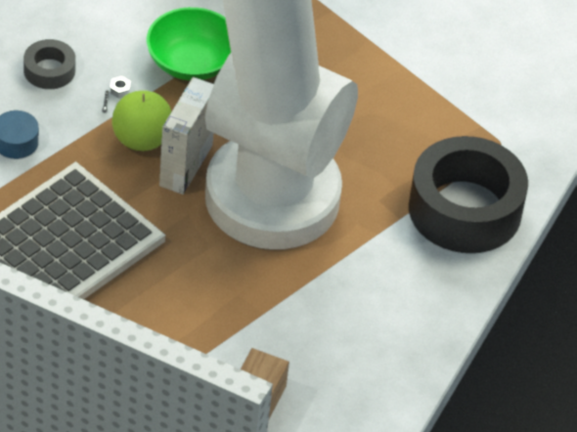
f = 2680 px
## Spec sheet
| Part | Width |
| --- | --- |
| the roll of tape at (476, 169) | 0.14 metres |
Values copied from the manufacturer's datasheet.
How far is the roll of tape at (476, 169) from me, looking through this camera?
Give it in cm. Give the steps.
Real span = 14.0 cm (your figure)
Opposite edges: (412, 183), (523, 205)
Apparent span = sqrt((523 - 412)^2 + (205 - 183)^2) = 113 px
Distance from the camera = focal length * real span / apparent span = 2680 * 14.0 / 113 = 332.0 cm
